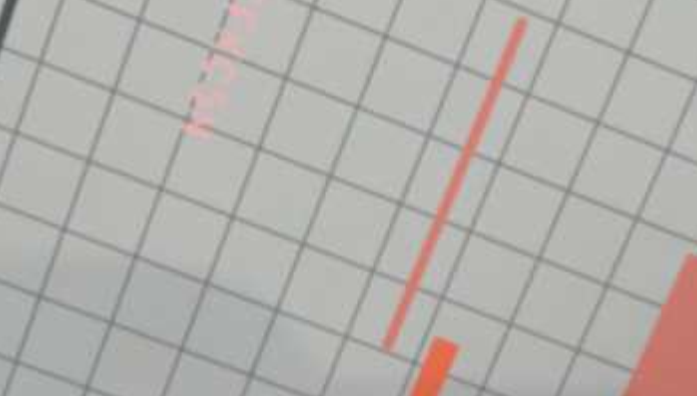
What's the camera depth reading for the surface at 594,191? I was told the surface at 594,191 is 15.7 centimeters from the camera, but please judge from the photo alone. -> 13.6 centimeters
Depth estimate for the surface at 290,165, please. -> 13.9 centimeters
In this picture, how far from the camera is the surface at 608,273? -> 13.8 centimeters
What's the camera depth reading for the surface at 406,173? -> 13.8 centimeters
